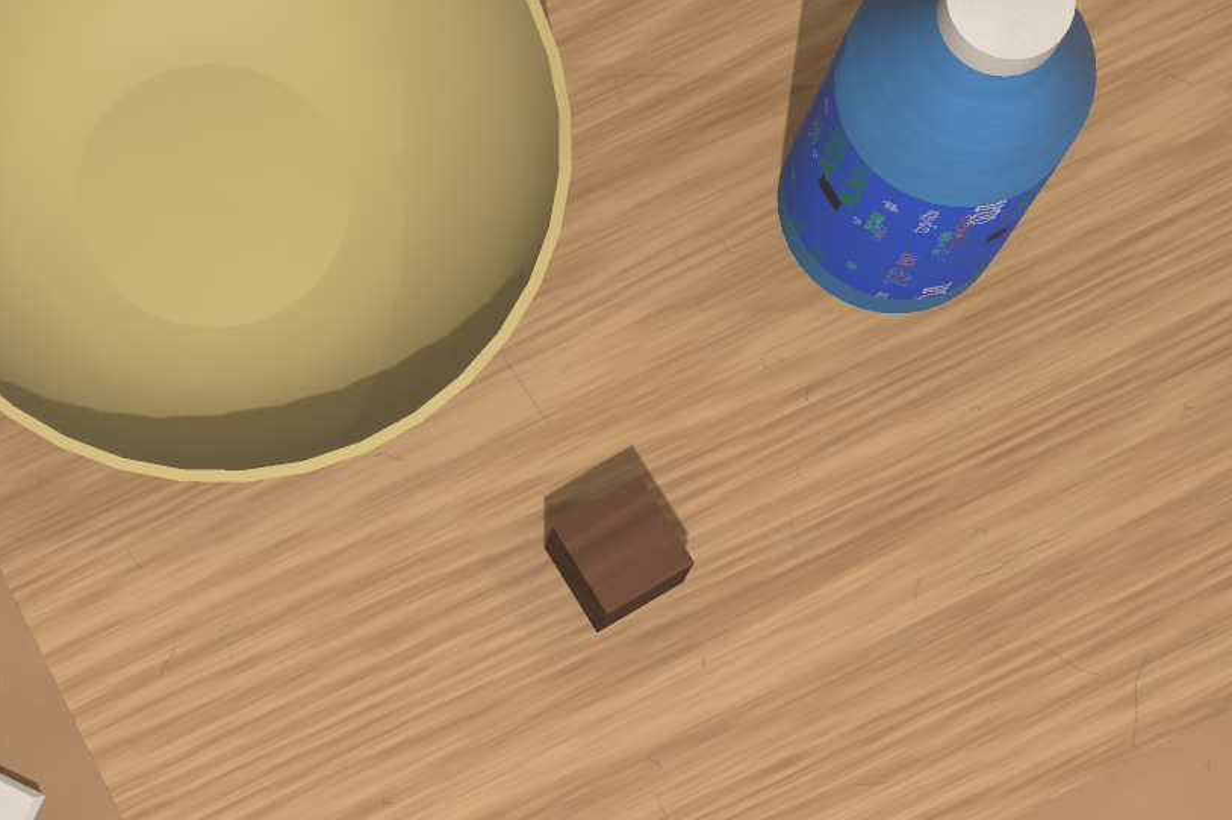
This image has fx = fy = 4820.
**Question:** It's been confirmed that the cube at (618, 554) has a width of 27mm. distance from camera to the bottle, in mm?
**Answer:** 1020mm

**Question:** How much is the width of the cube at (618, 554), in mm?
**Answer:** 27mm

